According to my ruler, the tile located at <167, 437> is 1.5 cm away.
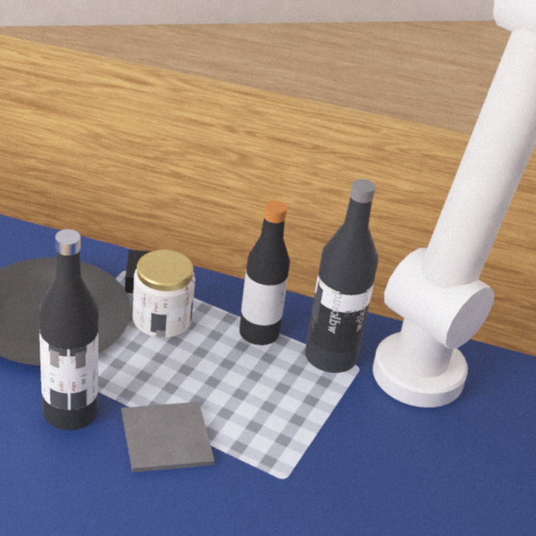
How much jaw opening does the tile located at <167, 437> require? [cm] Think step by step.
1.5 cm can't be right, so I'll go by the picture.
Distance ≈ 145.9 cm
Edge pixels: (127, 440), (206, 433)
Apparent span = √((206 − 127)² + (440 − 433)²) = 79 px
Focal length ≈ 1090 px
Physical span = distance × apparent span / focal length = 145.9 × 79 / 1090 = 10.6 cm
